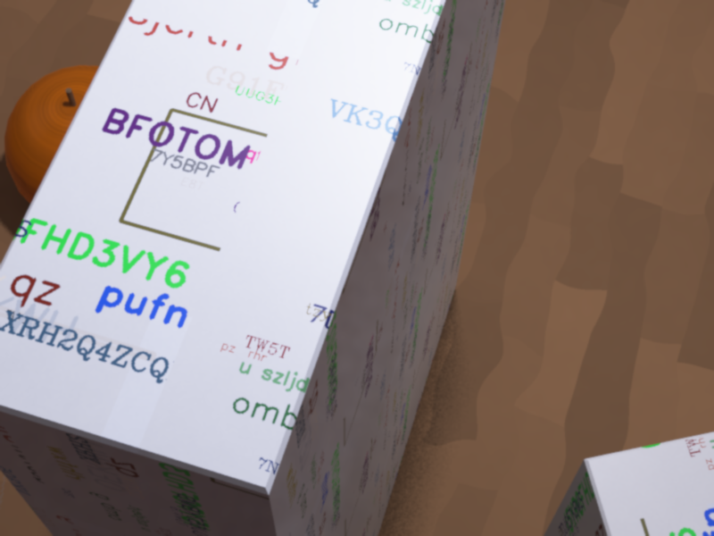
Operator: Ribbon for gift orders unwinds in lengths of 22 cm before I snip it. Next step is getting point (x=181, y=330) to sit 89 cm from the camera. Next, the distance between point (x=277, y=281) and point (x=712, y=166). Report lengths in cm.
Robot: 42.1
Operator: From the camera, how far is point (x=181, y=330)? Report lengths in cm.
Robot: 20.9
